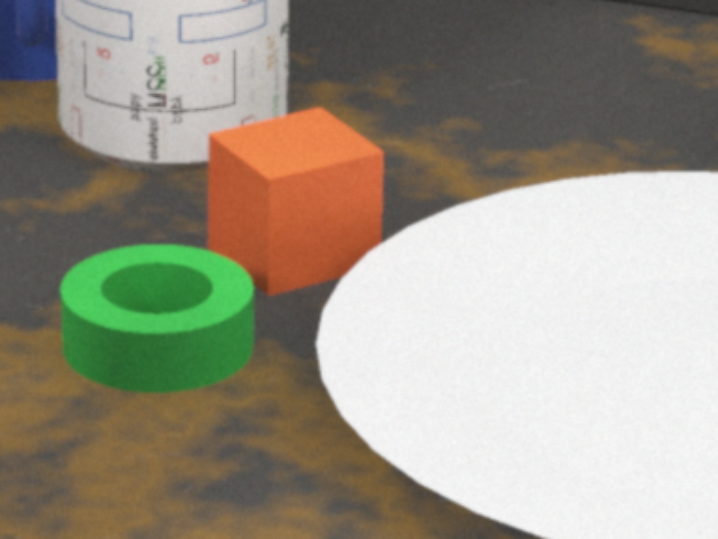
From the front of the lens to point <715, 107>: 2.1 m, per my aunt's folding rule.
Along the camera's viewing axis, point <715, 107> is 2.1 m out.
